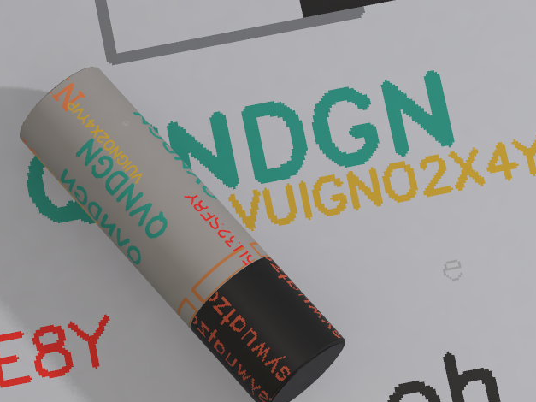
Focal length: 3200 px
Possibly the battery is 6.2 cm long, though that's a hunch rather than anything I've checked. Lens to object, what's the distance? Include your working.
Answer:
Physical span ≈ 6.7 cm
Opposite edges: (49, 91), (311, 383)
Apparent span = sqrt((311 - 49)^2 + (383 - 91)^2) = 392 px
Depth = focal length * physical span / apparent span = 3200 * 6.7 / 392 = 54.7 cm
